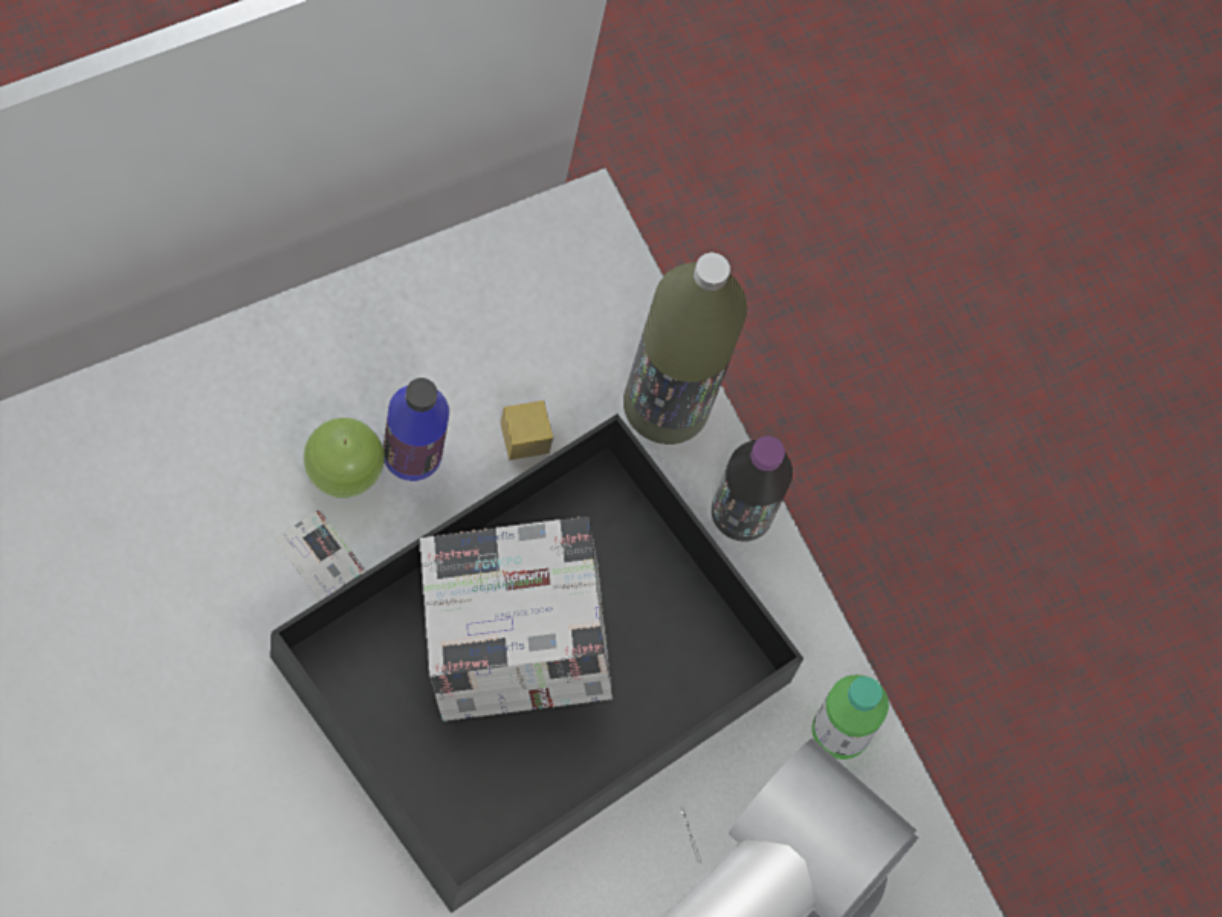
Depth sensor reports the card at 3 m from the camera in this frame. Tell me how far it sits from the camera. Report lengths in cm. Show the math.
Depth = 300.0 cm (your figure)
So the depth is 300.0 cm.
